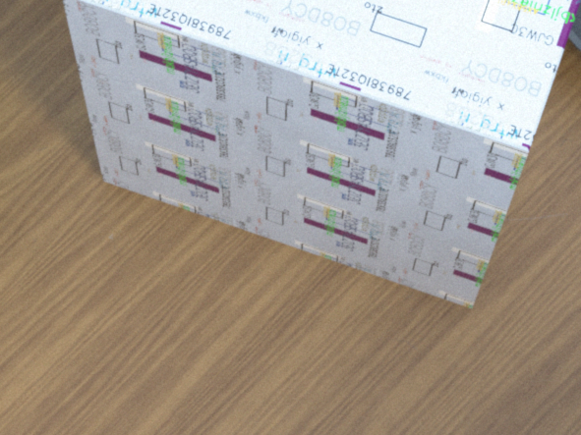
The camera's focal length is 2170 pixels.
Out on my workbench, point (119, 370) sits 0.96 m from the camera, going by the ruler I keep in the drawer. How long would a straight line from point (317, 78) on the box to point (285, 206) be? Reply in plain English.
Straight line: 0.161 m.
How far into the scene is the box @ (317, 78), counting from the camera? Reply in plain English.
The camera is 0.77 m from the box @ (317, 78).
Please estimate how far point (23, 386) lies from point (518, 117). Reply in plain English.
It comes to 0.297 m.
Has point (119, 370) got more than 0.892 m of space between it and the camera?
yes
